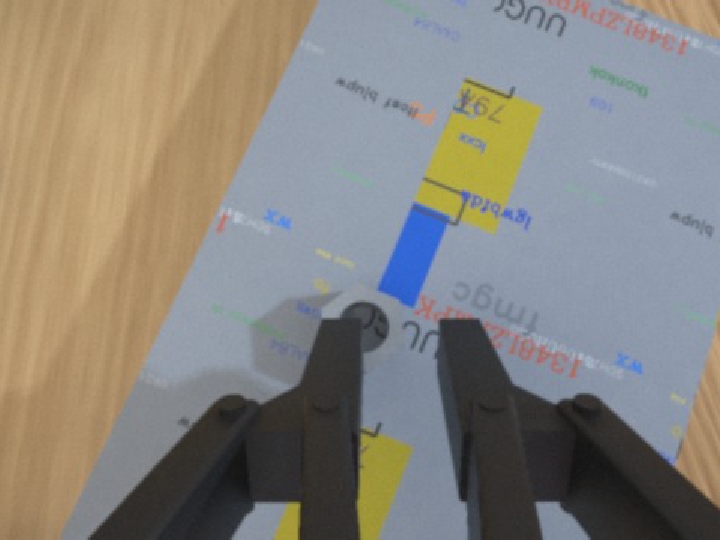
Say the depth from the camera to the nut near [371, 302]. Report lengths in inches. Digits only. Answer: 6.1
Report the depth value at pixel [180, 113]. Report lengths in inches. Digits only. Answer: 7.6
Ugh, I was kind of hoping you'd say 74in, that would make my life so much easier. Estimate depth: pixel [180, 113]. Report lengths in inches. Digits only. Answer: 7.6
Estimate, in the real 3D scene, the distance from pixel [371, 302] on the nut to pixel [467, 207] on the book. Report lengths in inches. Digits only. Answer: 1.6
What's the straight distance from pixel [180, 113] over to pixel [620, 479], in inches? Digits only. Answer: 6.3
